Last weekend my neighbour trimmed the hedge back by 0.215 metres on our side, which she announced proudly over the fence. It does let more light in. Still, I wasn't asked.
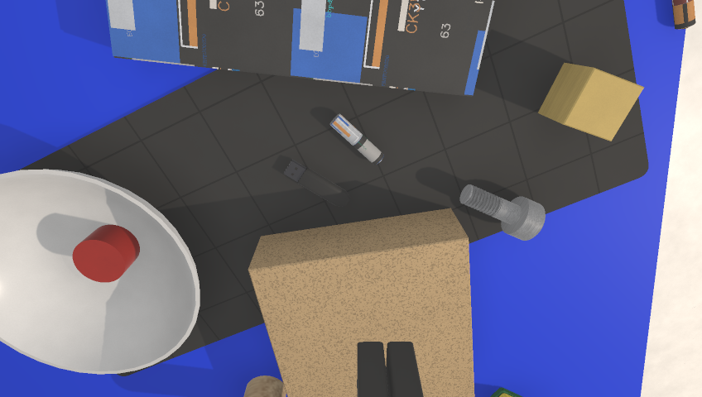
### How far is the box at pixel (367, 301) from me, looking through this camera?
0.284 metres

